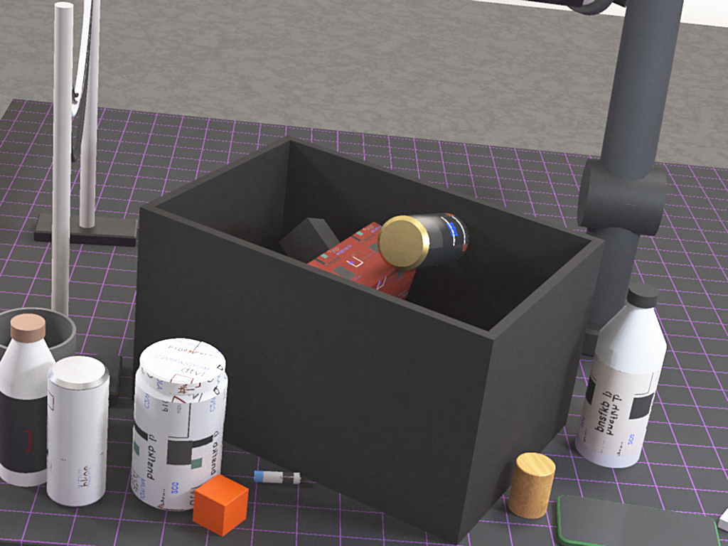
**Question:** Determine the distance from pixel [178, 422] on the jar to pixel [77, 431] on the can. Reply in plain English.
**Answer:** Around 0.09m, point to point.

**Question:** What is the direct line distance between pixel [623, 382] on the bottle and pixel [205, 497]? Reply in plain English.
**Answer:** It's about 0.43m.

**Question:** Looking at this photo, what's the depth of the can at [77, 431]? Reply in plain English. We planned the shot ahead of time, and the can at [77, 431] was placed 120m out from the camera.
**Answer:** That 120m doesn't fit this picture. I'd estimate 1.22m.

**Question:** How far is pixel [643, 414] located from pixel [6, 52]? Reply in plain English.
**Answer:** About 3.62m.

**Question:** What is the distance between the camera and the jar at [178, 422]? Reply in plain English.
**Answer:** About 1.22m from the camera.

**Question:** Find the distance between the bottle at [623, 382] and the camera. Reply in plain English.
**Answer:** The depth is 1.37m.

